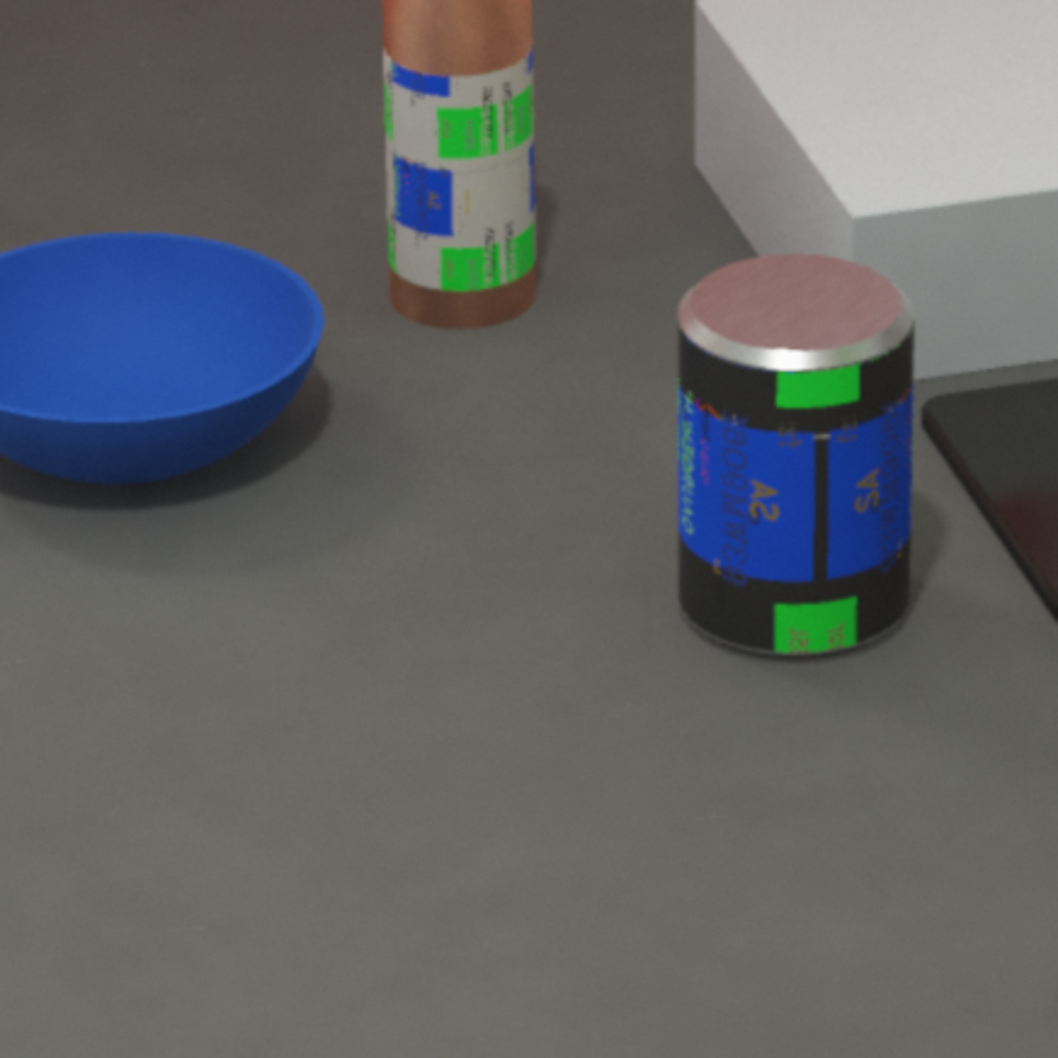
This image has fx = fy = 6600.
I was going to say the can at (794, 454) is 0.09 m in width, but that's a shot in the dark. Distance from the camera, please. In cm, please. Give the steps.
Physical size ≈ 7.3 cm
Edges: (678, 457), (911, 457)
Size in pixels = 911 − 678 = 233 px
Depth = focal length × physical size / size in pixels = 6600 × 7.3 / 233 = 206.8 cm
